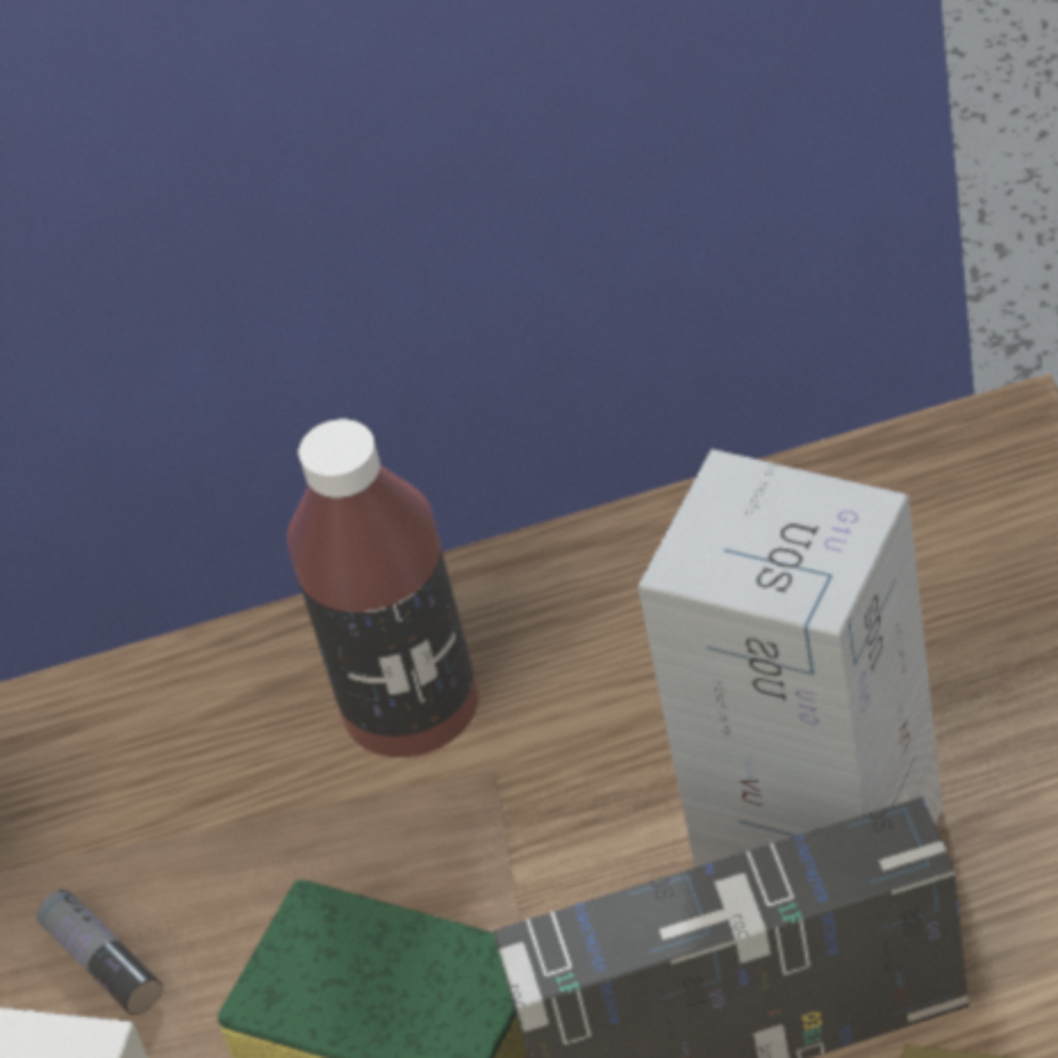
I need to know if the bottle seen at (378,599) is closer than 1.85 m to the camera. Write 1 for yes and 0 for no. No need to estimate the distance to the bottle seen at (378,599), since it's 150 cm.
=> 1
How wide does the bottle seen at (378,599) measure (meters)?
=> 0.06
